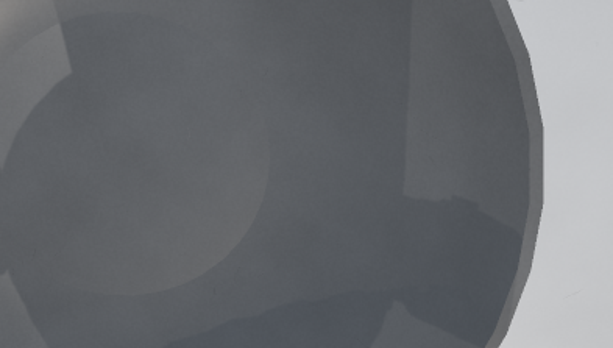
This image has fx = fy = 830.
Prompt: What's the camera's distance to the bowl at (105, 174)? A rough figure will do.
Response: 9 in

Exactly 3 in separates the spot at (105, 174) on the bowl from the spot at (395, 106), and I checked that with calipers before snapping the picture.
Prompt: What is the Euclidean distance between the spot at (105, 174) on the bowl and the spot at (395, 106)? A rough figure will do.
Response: 3 in

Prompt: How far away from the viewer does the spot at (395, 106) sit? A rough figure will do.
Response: 8 in

